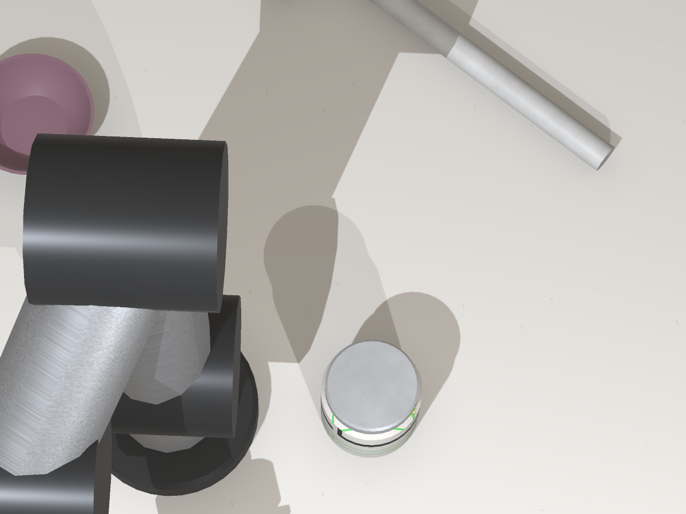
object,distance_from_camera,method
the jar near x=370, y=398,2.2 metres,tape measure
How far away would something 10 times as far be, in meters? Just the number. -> 22
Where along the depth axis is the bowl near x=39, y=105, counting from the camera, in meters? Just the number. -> 2.41
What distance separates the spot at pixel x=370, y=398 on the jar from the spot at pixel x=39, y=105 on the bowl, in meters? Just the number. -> 0.52
